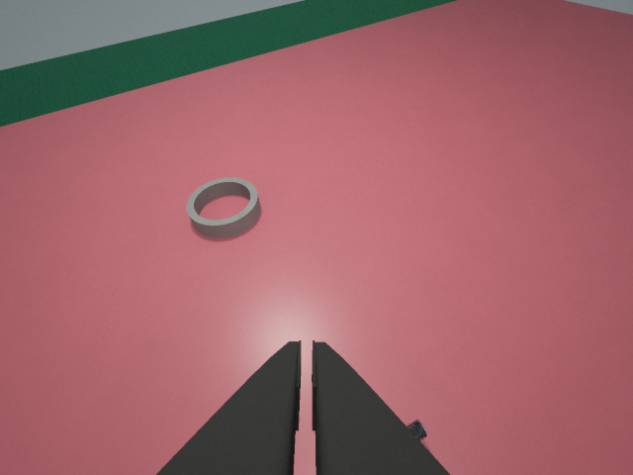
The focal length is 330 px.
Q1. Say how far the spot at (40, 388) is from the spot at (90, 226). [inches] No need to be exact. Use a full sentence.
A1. Taking depth into account, the spot at (40, 388) and the spot at (90, 226) are 9 inches apart.

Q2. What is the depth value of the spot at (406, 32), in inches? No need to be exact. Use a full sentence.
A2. Relative to the camera, the spot at (406, 32) sits at a depth of 36 inches.

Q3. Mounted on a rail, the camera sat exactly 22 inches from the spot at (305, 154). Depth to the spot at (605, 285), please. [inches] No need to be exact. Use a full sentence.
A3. The spot at (605, 285) sits 14 inches from the camera.

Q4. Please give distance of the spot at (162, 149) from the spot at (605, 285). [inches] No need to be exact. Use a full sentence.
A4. Measured in 3D, the distance from the spot at (162, 149) to the spot at (605, 285) is 26 inches.

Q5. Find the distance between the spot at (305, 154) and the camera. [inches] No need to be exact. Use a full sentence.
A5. The z-distance from the camera to the spot at (305, 154) is 22 inches.

